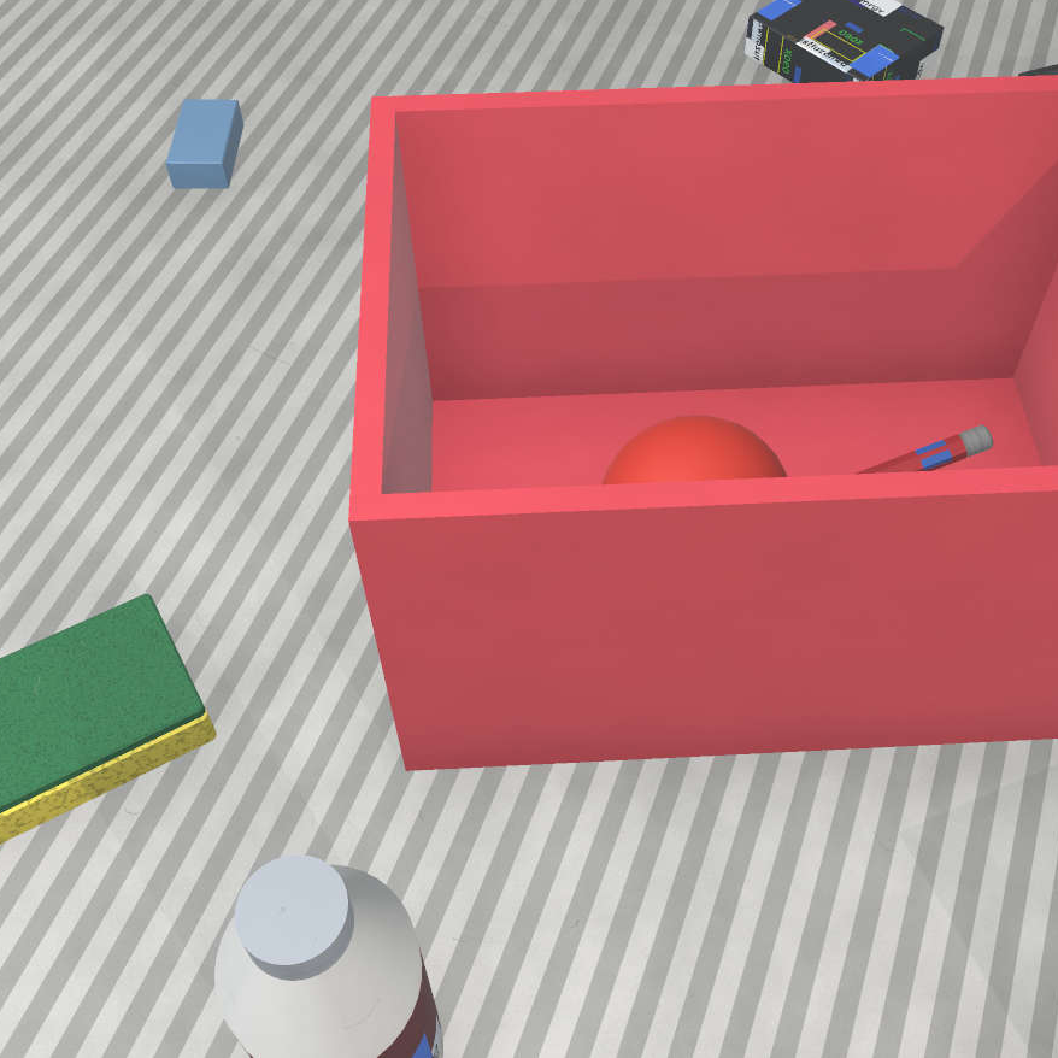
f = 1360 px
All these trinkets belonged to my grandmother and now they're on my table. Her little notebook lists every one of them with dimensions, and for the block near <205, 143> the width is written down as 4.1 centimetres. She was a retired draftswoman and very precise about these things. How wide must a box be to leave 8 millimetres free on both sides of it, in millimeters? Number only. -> 57
